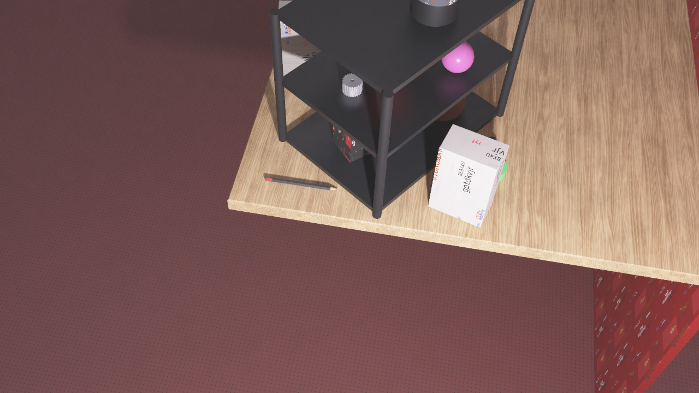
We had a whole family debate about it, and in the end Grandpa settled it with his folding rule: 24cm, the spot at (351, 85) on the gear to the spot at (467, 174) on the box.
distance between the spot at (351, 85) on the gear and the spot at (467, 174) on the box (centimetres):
24
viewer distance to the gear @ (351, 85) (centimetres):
126.6
